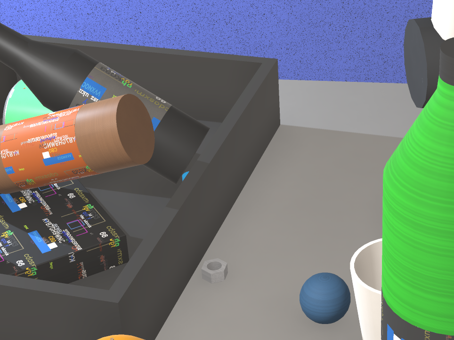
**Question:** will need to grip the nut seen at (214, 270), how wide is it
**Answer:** 22 millimeters

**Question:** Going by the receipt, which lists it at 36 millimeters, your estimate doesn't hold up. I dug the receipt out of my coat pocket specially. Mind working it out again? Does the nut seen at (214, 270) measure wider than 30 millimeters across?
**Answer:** Yes

